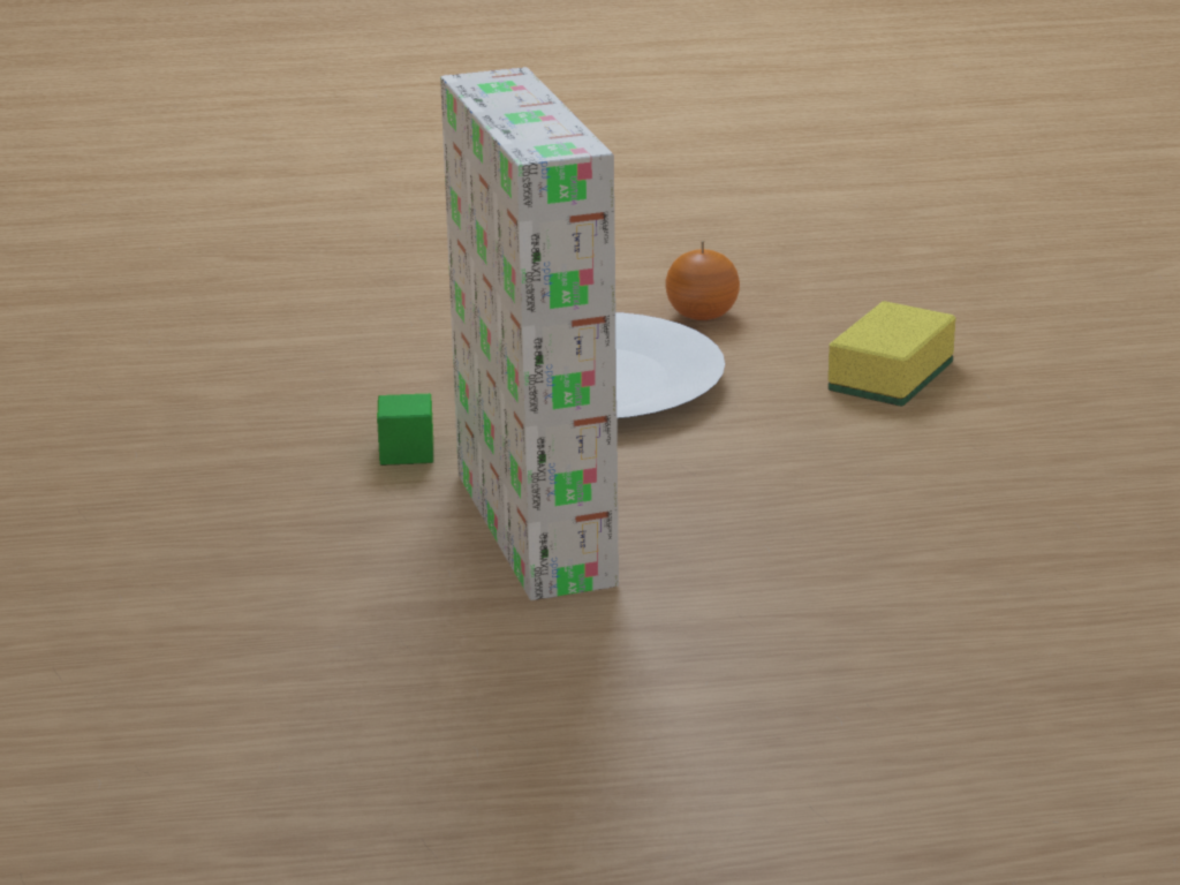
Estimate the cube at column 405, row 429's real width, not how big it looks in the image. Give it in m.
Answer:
0.04 metres.
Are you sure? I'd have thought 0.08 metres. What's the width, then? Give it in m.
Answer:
0.04 metres.
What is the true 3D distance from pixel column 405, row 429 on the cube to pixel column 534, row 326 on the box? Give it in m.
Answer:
0.28 metres.
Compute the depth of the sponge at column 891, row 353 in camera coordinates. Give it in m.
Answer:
1.73 metres.
